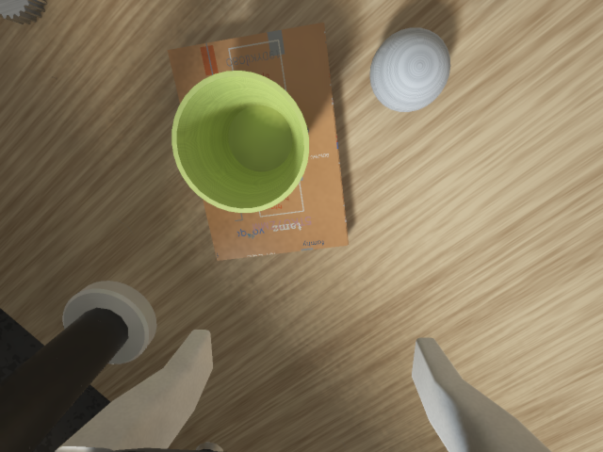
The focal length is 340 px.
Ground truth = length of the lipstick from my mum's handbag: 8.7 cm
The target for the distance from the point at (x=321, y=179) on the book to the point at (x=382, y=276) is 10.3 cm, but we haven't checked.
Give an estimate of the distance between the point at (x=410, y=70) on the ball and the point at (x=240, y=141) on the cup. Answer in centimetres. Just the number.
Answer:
13.6
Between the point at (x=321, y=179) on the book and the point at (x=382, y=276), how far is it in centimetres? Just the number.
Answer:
11.9
